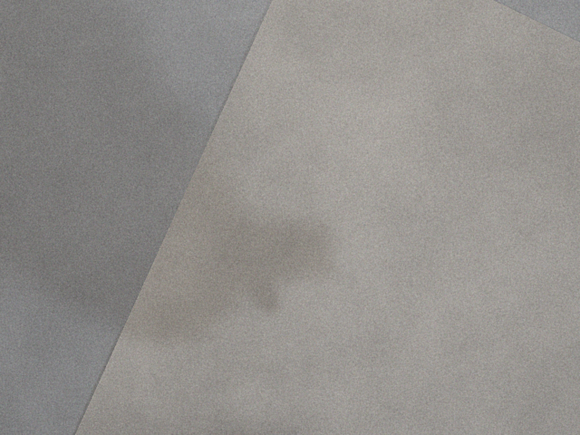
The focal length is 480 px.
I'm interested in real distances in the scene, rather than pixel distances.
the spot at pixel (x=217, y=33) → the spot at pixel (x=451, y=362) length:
149 mm.
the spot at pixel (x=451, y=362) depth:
180 mm.
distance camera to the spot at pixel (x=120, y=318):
187 mm.
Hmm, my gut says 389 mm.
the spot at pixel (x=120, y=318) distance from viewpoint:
187 mm.
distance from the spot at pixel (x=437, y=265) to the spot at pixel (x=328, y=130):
64 mm.
